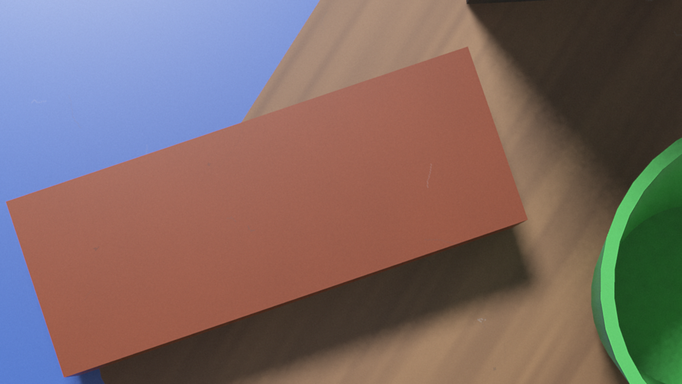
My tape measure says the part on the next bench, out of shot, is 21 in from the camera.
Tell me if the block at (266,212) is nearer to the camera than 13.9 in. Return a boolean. False
